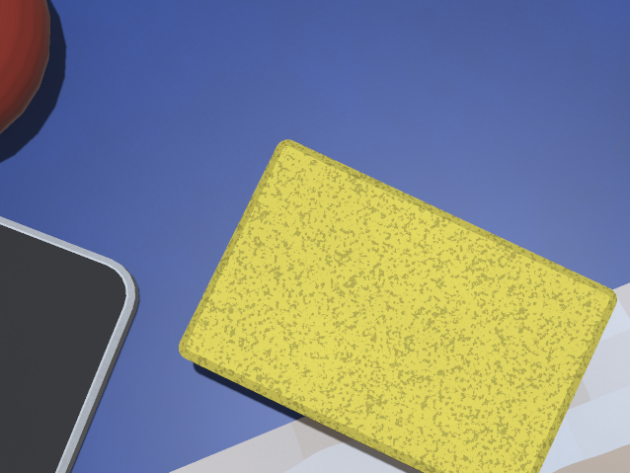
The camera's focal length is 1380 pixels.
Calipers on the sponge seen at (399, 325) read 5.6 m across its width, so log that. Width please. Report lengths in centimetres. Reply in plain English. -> That 5.6 m doesn't fit this picture. I'd estimate 5.6 centimetres.
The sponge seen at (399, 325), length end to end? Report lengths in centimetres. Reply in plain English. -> It comes to about 8.6 centimetres.
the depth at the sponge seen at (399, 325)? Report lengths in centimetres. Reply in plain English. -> Estimated at 31.5 centimetres.
